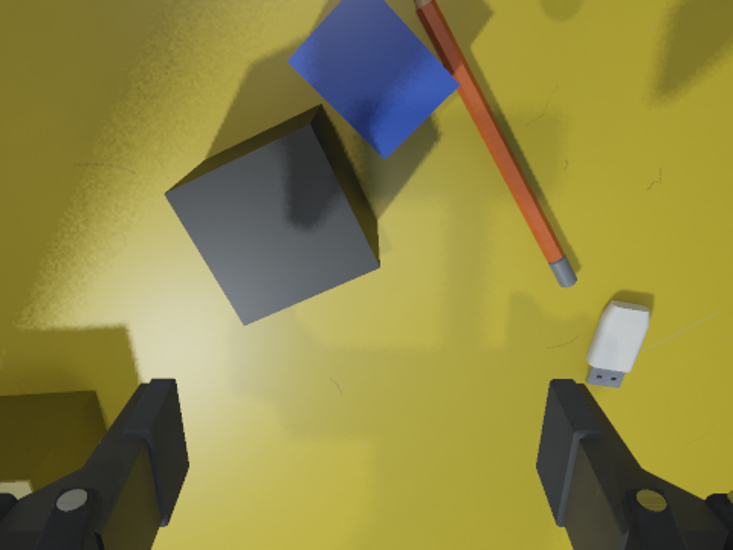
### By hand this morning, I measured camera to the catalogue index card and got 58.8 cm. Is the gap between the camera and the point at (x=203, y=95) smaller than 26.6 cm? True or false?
True

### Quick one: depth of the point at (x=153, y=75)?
Depth: 20.8 cm.

